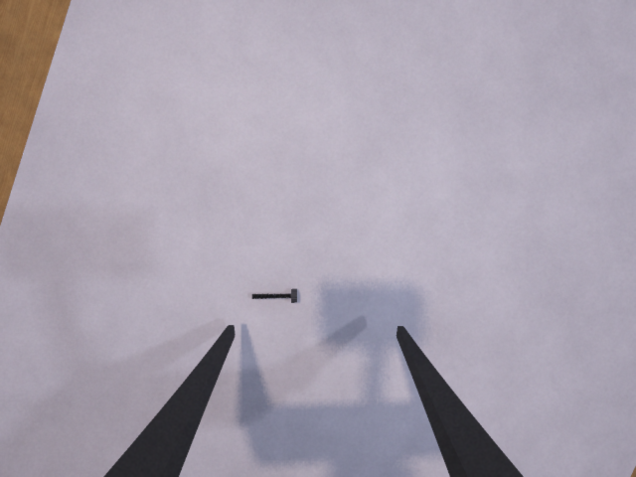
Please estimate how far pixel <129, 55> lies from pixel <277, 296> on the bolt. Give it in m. roughly 0.18 m
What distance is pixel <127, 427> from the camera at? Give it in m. roughly 0.185 m
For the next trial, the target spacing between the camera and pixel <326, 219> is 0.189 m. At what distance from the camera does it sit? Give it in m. roughly 0.186 m
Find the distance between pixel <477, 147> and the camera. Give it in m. roughly 0.194 m
